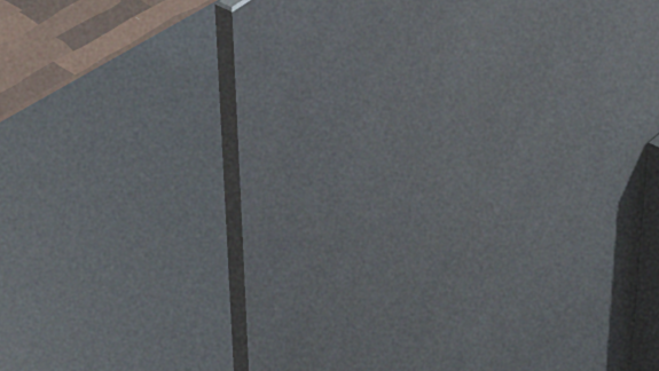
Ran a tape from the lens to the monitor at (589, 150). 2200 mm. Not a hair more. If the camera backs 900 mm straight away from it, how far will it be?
3100 mm
